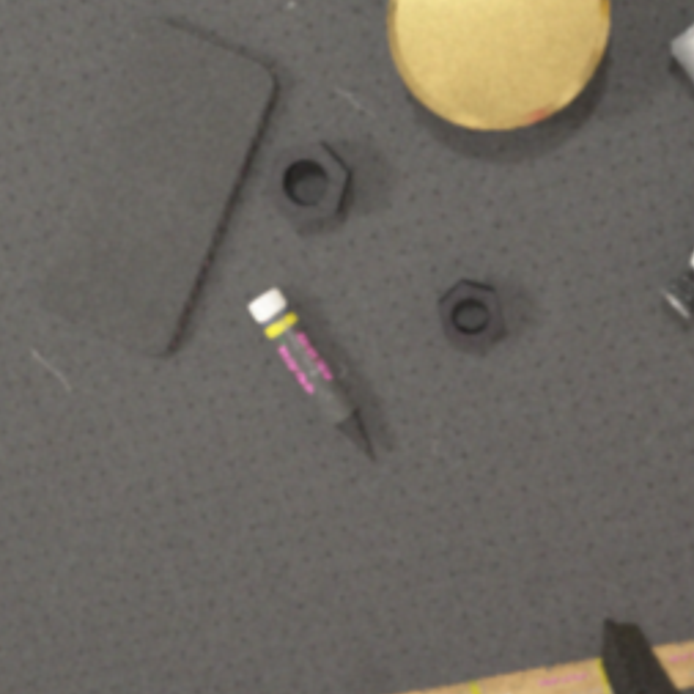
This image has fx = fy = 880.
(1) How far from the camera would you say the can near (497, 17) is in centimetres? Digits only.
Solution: 32.2
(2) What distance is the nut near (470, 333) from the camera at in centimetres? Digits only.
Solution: 38
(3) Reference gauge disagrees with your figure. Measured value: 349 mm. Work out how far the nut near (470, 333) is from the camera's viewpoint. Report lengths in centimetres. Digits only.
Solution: 34.9
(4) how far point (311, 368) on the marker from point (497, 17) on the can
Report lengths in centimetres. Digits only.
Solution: 15.4
